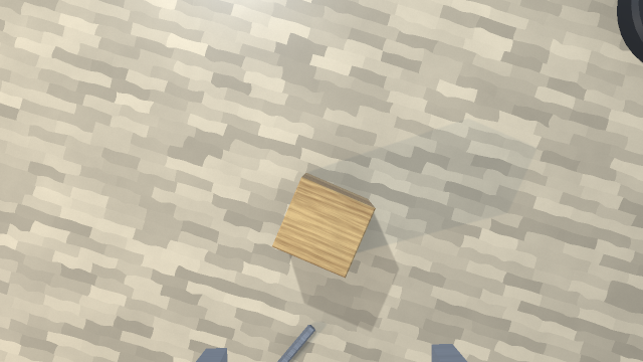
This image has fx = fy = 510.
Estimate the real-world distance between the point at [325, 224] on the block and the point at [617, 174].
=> Just about 21.8cm.
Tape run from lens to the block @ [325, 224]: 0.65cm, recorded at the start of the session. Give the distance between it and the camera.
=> Roughly 30.2cm. The 0.65cm figure must have the wrong number or unit.
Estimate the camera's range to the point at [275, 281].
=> Depth: 36.8cm.
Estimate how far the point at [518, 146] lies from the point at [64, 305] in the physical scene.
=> My estimate is 34.8cm.
